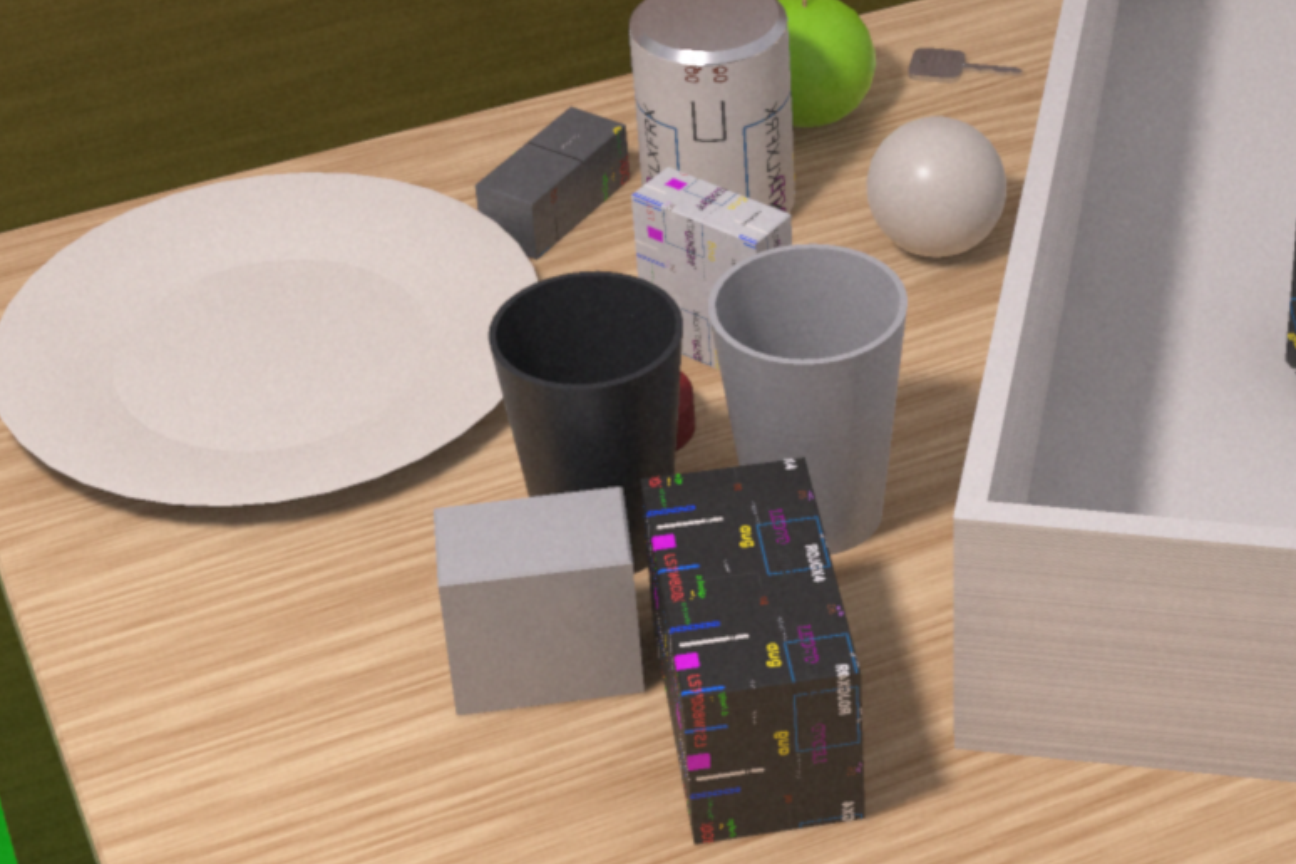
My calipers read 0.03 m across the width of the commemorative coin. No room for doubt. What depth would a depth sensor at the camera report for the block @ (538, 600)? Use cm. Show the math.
Real size ≈ 7.4 cm
Edge pixels: (442, 612), (634, 589)
Size in the image = √((634 − 442)² + (612 − 589)²) = 193 px
Focal length ≈ 3030 px
Depth = focal length × real size / size in the image = 3030 × 7.4 / 193 = 116.2 cm
